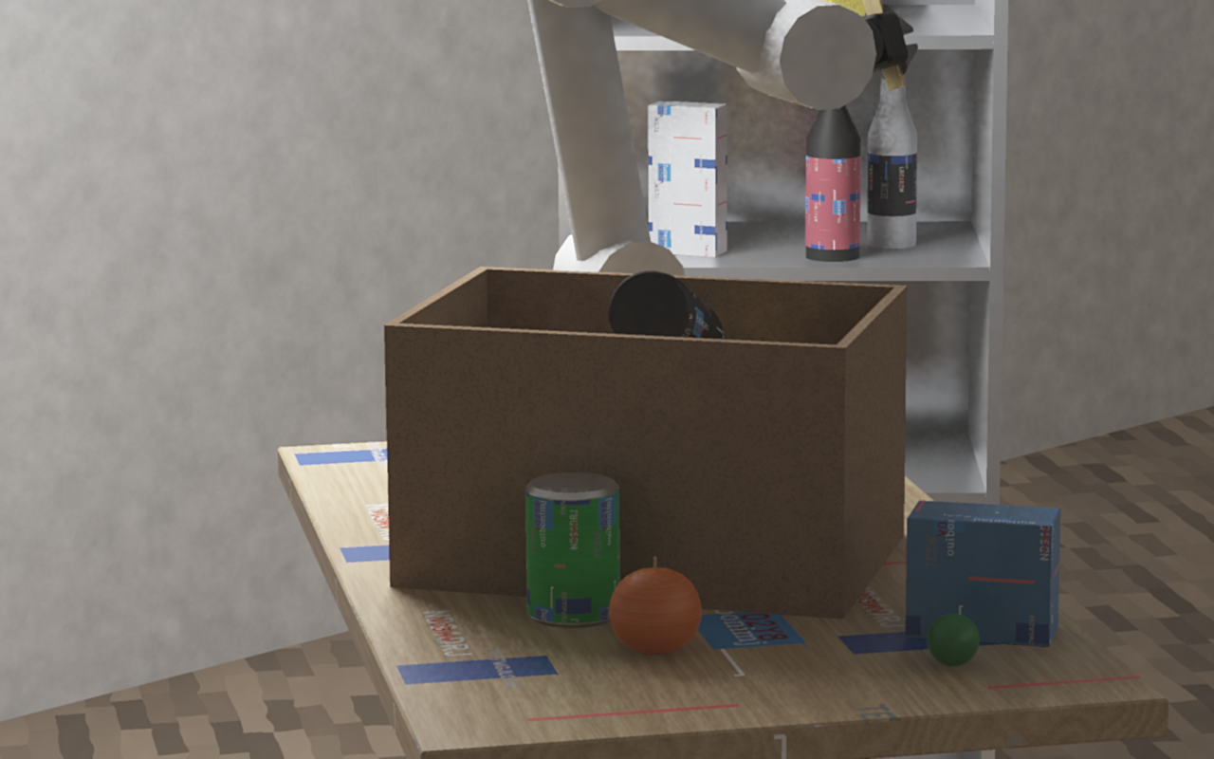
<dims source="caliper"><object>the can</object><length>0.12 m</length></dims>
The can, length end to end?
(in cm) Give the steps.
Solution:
True size ~ 12.0 cm (given)
No estimate is needed, so the answer is 12.0 cm.
